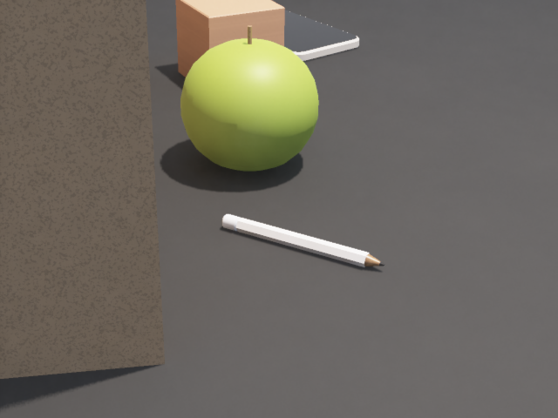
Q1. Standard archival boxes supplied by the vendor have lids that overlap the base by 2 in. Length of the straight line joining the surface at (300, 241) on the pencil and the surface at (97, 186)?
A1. Roughly 6 in.

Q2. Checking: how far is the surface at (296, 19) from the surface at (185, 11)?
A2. Roughly 6 in in a straight line.

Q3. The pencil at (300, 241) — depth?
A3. Roughly 18 in from the viewpoint.

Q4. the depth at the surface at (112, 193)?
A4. 13 in or so.

